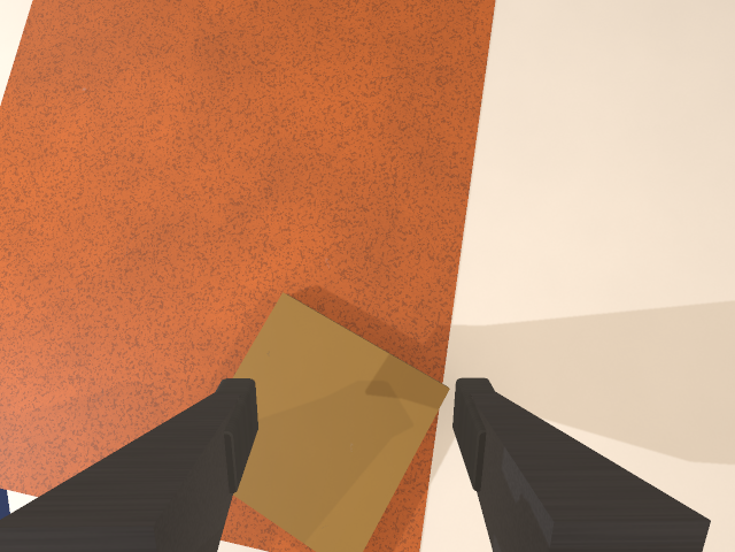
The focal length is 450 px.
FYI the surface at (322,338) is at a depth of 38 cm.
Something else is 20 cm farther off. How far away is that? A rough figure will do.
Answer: 58 cm
